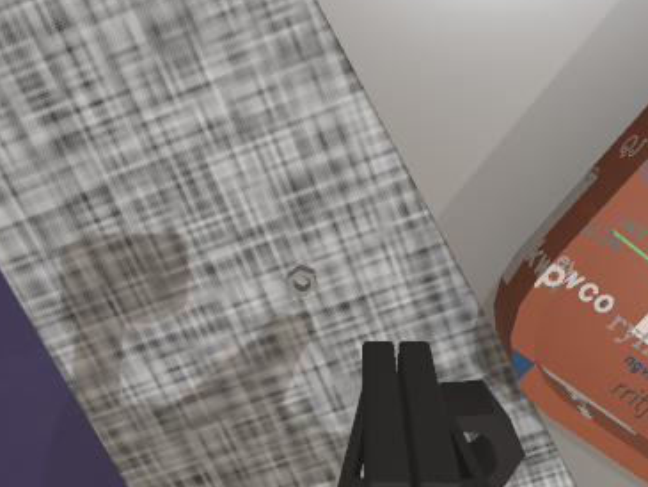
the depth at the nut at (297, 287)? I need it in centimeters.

21.6 centimeters

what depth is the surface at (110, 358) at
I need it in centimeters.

23.3 centimeters

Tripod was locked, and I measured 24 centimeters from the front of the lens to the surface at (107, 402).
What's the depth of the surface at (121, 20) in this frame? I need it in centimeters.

18.2 centimeters

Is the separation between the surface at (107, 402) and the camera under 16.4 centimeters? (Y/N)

N

